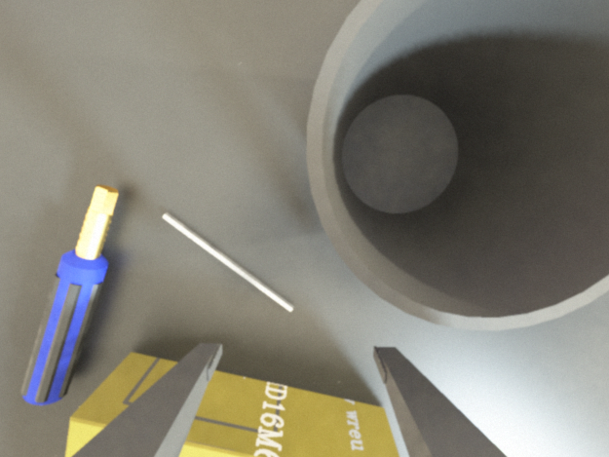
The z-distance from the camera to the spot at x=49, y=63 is 13.5 centimeters.
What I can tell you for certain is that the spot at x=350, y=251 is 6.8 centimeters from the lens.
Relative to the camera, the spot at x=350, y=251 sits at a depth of 6.8 centimeters.
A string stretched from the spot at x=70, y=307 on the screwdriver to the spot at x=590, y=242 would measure 17.5 centimeters.
